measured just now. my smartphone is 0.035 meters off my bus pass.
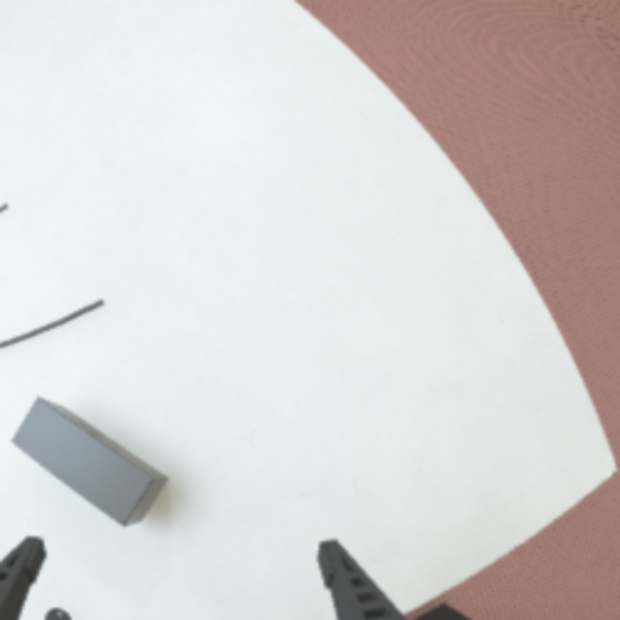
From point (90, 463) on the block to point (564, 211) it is 1.5 meters.
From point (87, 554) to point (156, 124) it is 0.351 meters.
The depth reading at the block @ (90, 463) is 0.224 meters.
